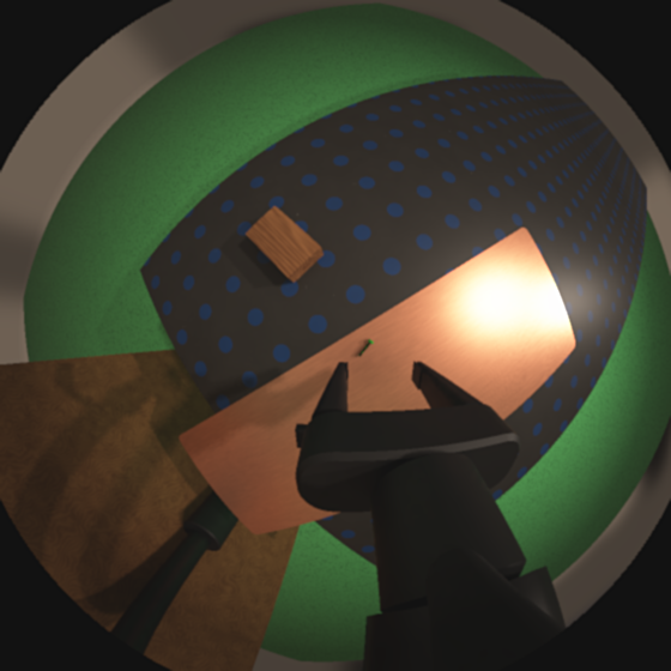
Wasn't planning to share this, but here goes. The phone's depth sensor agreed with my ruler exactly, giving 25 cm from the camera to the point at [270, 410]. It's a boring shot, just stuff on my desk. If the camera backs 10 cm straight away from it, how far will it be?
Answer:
That would be 35 cm.
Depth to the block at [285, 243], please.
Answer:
22.3 cm from the camera.
